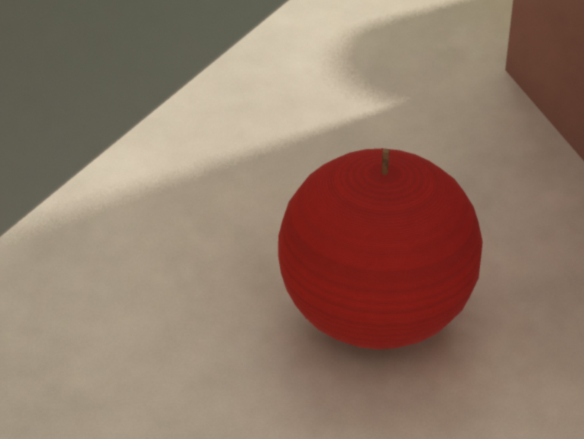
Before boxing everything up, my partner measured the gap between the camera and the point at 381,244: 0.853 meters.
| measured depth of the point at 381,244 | 0.853 meters |
